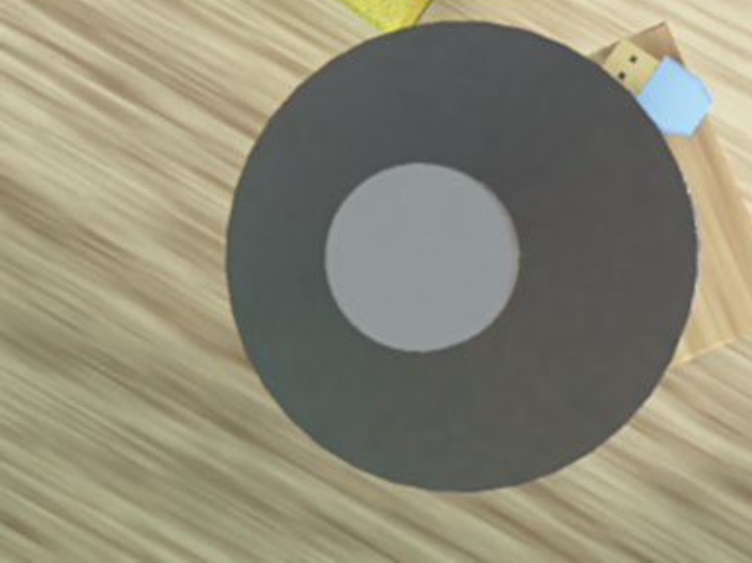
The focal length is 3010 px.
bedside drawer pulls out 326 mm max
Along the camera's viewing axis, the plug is 785 mm out.
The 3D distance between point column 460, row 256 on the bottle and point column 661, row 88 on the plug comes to 307 mm.
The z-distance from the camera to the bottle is 481 mm.
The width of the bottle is 87 mm.
